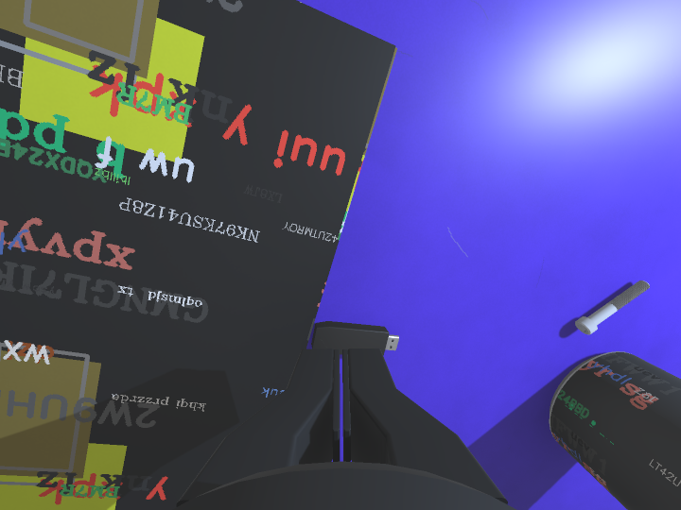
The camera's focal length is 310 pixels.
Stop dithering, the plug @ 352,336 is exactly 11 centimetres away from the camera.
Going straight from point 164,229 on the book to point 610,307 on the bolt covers 17.1 centimetres.
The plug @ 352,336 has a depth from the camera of 11 centimetres.
